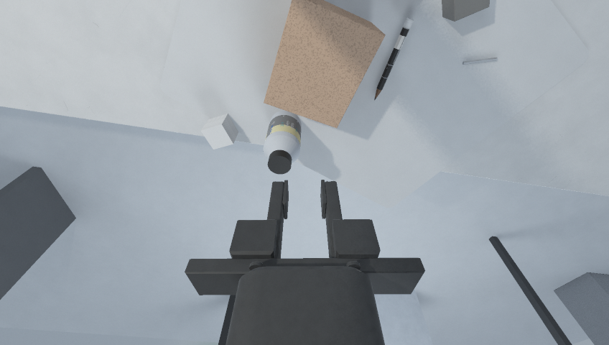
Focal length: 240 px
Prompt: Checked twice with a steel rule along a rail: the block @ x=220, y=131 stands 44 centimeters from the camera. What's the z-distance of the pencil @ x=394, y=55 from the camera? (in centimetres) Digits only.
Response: 38.3

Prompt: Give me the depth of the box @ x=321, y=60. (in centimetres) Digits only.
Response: 31.3

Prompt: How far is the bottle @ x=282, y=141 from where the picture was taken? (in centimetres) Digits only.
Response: 38.6

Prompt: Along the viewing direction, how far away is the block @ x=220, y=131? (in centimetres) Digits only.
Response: 44

